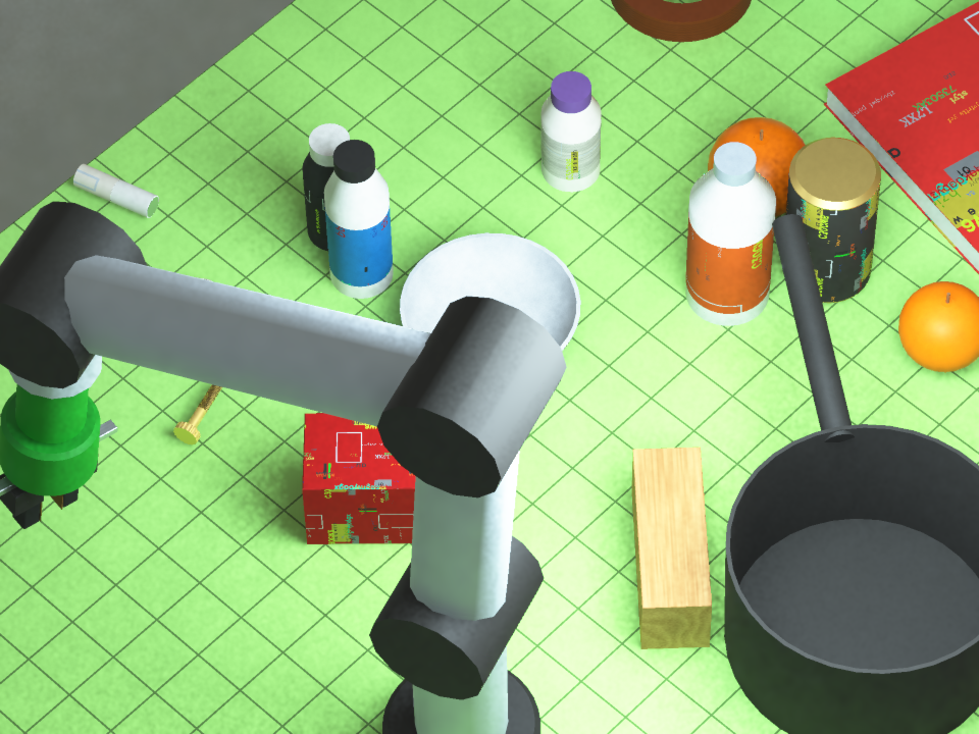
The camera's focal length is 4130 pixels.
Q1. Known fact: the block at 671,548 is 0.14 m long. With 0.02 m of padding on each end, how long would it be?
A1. 0.18 m

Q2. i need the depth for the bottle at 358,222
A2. Approximately 2.95 m

